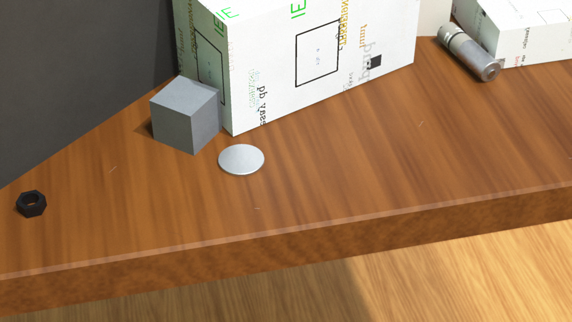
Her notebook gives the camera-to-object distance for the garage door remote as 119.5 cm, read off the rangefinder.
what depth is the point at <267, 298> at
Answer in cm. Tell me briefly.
About 123 cm from the camera.
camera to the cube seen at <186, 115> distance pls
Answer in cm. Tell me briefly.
Maybe 47 cm.
